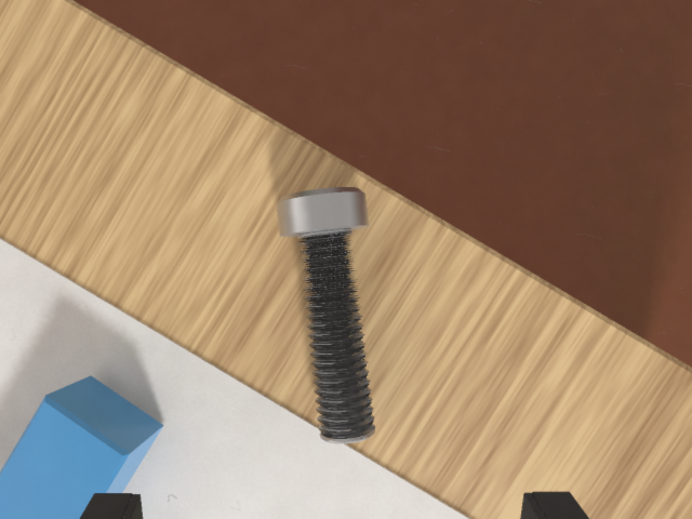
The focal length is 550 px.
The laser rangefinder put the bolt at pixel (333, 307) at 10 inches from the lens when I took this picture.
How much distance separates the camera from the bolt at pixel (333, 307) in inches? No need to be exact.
10 inches.
